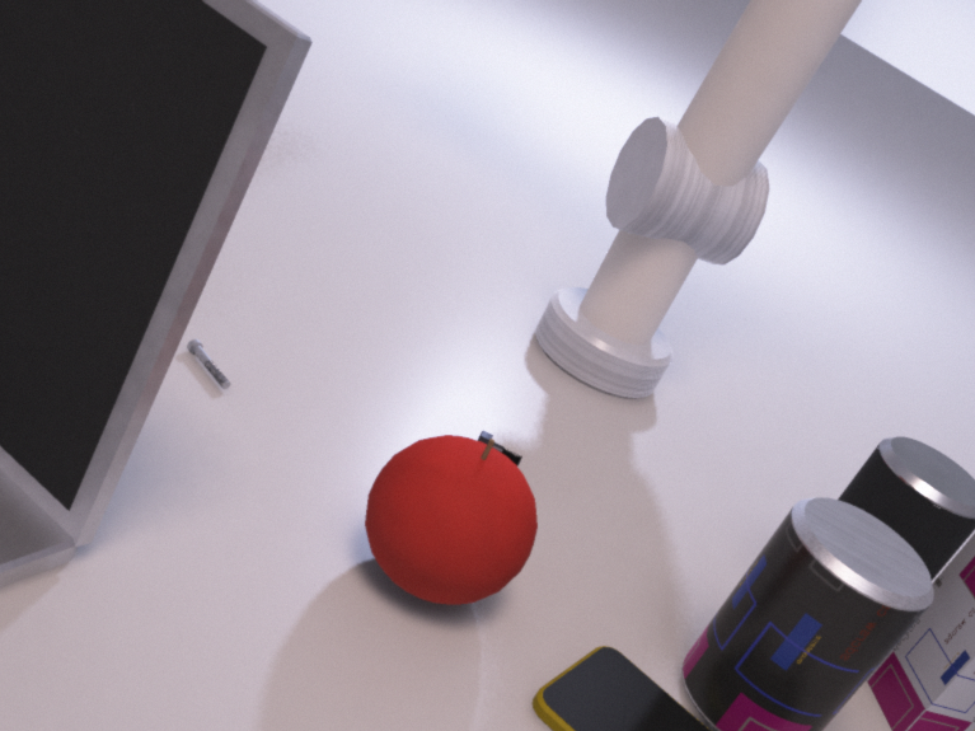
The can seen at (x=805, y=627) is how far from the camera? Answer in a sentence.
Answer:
The depth is 0.48 m.
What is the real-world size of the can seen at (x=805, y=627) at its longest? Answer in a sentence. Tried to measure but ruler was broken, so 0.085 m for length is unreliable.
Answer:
My estimate is 0.126 m.
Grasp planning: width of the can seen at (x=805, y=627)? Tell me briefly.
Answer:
Probably around 0.071 m.
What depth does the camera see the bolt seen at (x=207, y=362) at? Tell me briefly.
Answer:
Close to 0.571 m.
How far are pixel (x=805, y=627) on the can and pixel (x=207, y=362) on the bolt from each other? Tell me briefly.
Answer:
0.33 m
